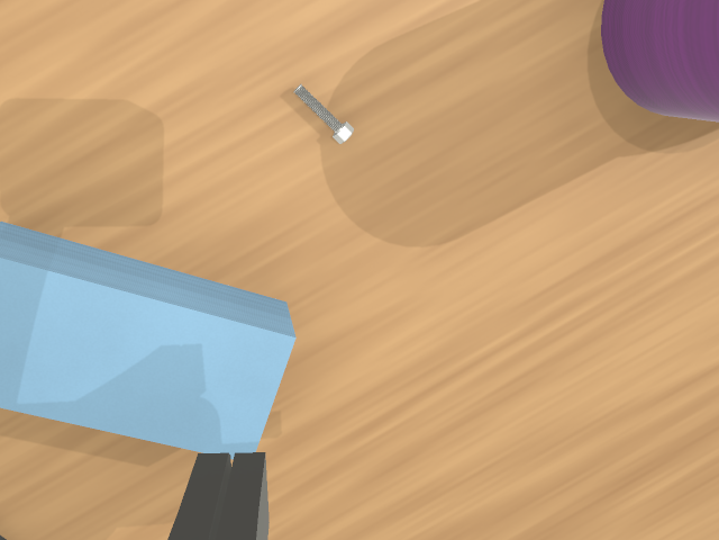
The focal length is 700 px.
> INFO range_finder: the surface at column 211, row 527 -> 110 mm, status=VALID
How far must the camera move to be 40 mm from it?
70 mm
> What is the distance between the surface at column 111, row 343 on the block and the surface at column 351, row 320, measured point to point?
~93 mm
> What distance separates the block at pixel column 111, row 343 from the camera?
~222 mm
